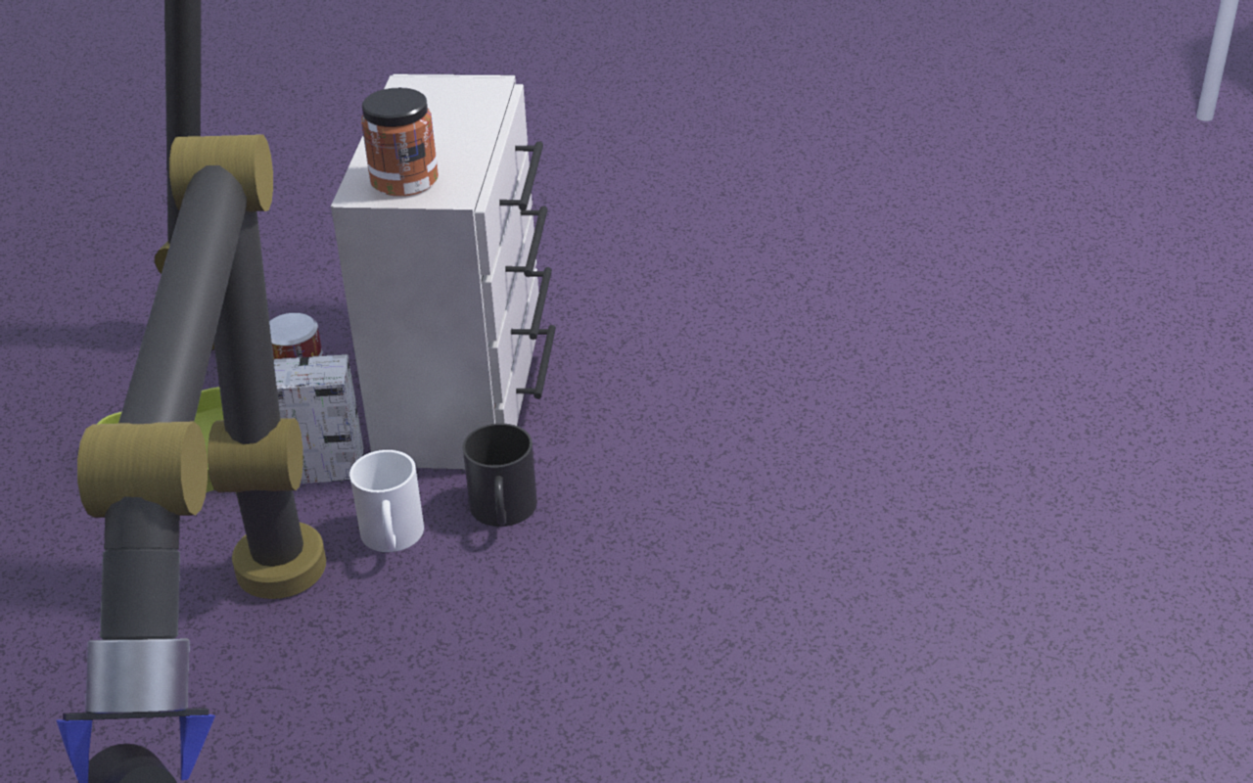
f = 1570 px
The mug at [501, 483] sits 1.89 meters from the camera.
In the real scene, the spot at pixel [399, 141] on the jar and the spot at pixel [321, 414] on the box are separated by 0.38 meters, point to point.
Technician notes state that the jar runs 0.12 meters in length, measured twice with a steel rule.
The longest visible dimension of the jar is 0.12 meters.
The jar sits 1.74 meters from the camera.
